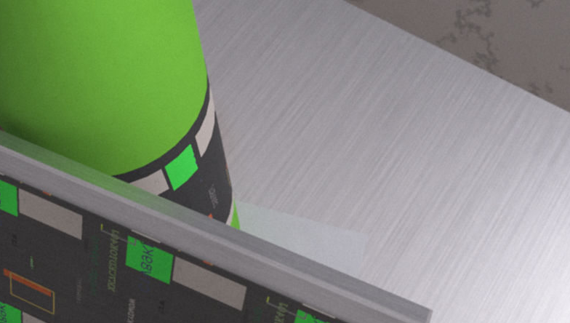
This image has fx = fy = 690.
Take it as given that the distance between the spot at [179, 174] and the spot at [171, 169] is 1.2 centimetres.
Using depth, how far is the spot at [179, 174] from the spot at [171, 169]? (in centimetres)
1.2
